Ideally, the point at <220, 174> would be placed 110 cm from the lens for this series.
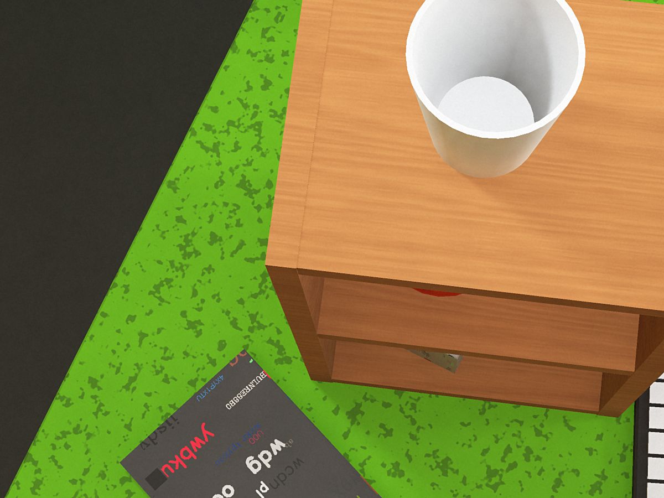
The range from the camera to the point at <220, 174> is 129 cm.
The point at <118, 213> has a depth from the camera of 194 cm.
